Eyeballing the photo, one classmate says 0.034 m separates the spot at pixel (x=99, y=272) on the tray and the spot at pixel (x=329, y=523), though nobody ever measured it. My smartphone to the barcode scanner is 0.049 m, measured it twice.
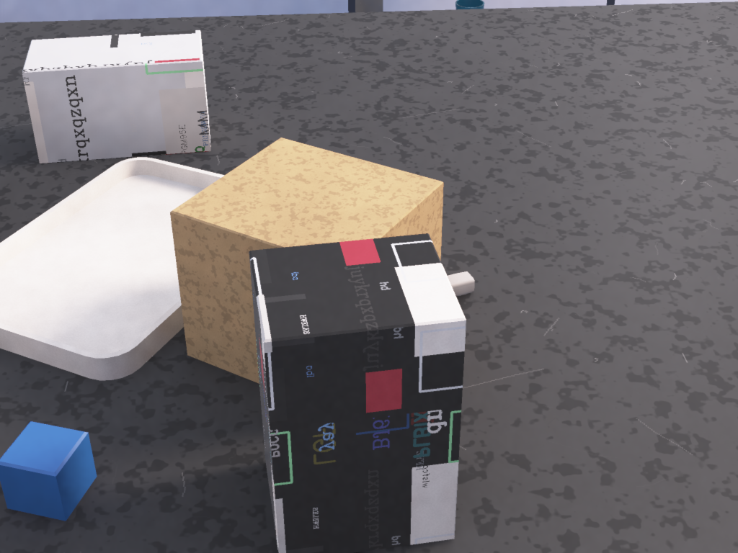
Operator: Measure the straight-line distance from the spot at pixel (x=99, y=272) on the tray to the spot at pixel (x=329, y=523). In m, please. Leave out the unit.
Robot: 0.266
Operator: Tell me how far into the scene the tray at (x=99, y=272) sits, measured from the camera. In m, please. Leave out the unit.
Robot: 0.654
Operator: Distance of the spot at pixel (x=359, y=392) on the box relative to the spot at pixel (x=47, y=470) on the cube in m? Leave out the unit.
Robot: 0.151
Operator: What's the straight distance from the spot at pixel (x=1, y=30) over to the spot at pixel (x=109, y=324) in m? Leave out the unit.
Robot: 0.506
